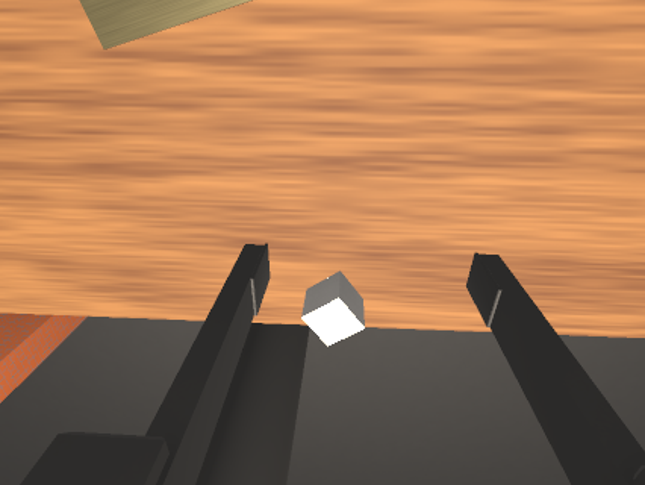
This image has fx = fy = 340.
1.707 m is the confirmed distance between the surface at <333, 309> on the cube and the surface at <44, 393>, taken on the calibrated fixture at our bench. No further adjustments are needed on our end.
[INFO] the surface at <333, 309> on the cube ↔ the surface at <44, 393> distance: 1.707 m
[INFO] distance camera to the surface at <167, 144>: 0.124 m
